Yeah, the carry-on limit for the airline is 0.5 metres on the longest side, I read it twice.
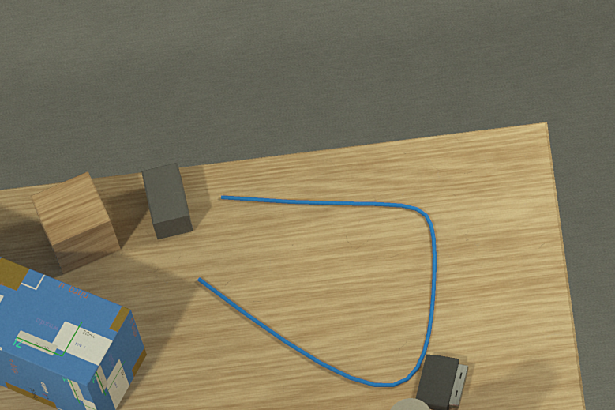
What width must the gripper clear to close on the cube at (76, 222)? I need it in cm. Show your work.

Distance ≈ 209.6 cm
Edges: (46, 235), (105, 209)
Size in pixels = sqrt((105 - 46)^2 + (235 - 209)^2) = 64 px
Focal length ≈ 2770 px
True size = distance * size in pixels / focal length = 209.6 * 64 / 2770 = 4.8 cm
